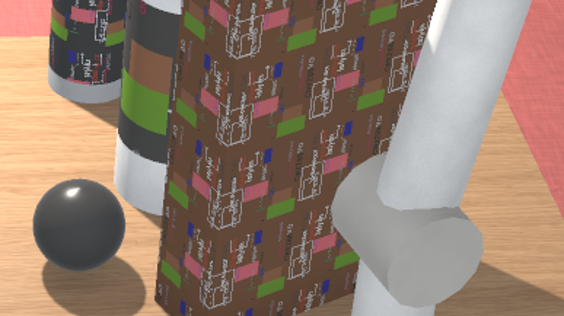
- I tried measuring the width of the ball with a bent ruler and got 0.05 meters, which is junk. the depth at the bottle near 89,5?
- approx. 1.62 meters
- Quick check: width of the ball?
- approx. 0.06 meters
